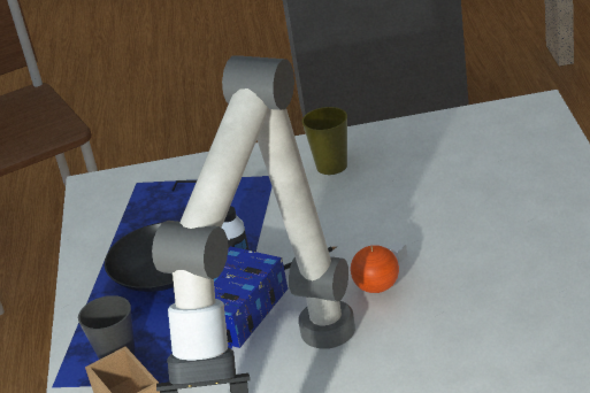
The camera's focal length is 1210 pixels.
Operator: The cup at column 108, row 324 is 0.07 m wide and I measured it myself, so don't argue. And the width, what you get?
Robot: 0.07 m.
